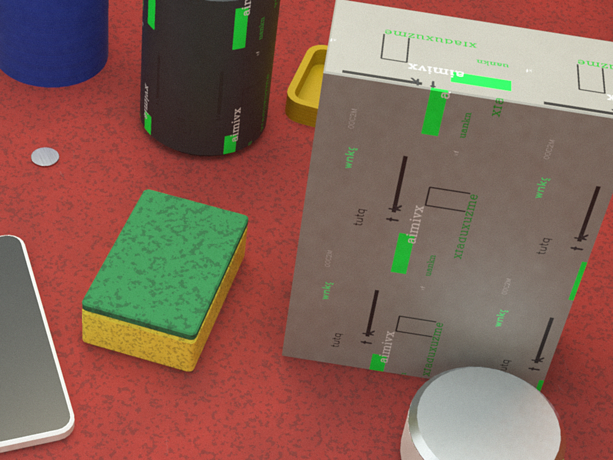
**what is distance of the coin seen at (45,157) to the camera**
Around 853 mm

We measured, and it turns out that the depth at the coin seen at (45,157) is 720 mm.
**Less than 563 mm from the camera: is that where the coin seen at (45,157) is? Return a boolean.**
False

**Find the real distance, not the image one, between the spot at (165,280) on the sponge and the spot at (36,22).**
Around 197 mm

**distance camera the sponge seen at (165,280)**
Around 626 mm

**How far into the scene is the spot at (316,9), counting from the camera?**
Around 855 mm

